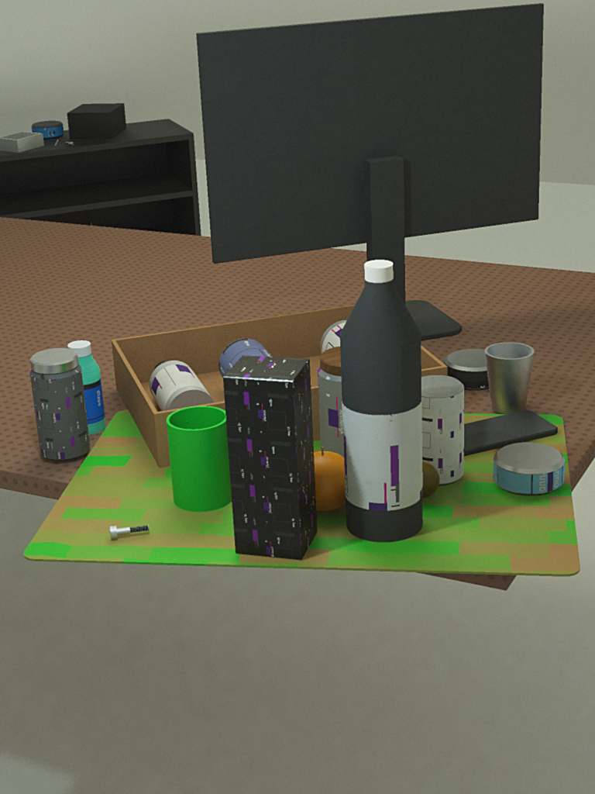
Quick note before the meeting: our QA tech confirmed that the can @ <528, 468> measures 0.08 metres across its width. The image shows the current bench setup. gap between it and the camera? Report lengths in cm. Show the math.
Real size = 8.0 cm (given)
Edge pixels: (493, 469), (564, 469)
Size in the image = 564 - 493 = 71 px
Focal length ~ 1330 px
Depth = focal length * real size / size in the image = 1330 * 8.0 / 71 = 149.9 cm
